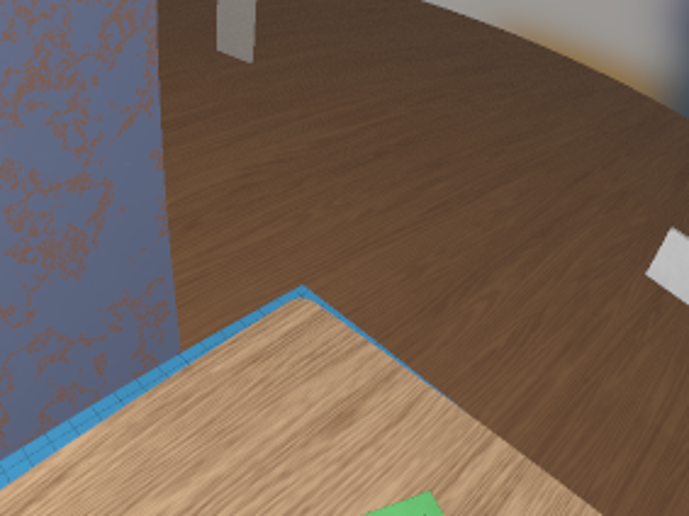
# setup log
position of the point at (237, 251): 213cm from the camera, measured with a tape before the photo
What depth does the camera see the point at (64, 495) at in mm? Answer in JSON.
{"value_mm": 409}
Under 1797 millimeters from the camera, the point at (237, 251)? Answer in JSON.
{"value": false}
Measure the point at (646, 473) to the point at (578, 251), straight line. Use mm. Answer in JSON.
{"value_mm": 1157}
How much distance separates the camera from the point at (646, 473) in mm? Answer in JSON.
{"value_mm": 1553}
